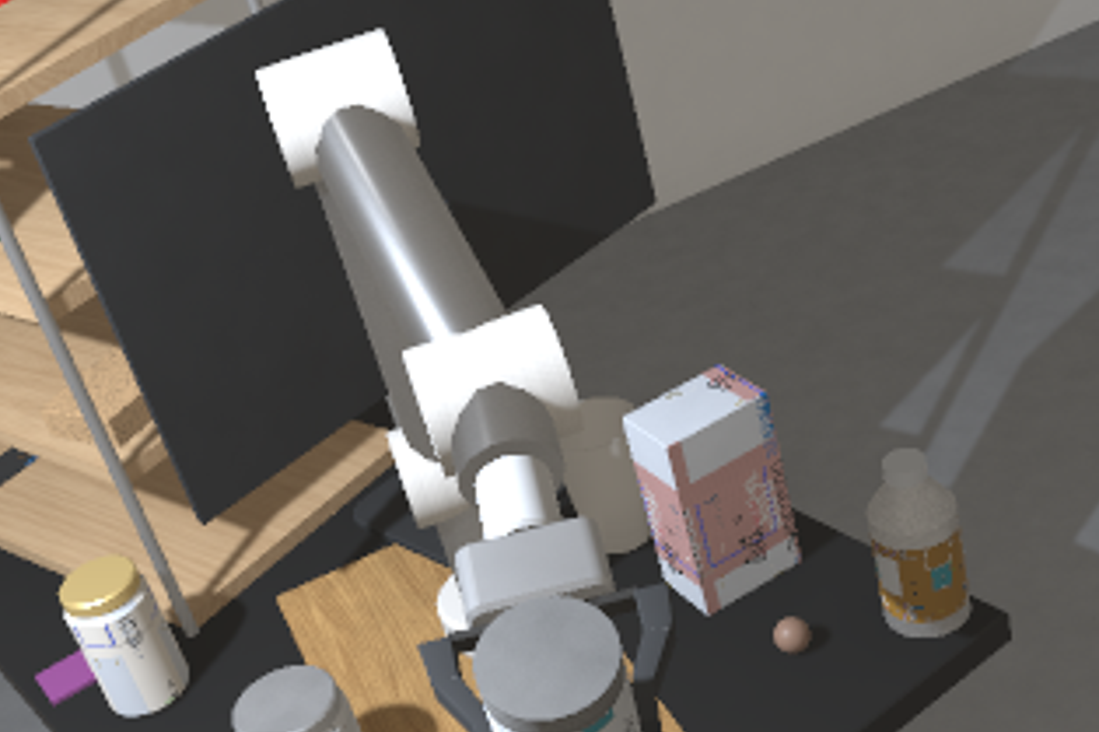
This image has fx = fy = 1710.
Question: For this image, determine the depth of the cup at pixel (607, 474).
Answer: That's 137.1 cm.

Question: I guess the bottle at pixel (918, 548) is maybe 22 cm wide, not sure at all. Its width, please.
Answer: Somewhere near 6 cm.

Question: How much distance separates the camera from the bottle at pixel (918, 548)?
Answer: Roughly 120 cm from the viewpoint.

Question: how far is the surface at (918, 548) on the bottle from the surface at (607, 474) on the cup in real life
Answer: About 27.3 cm, straight-line.

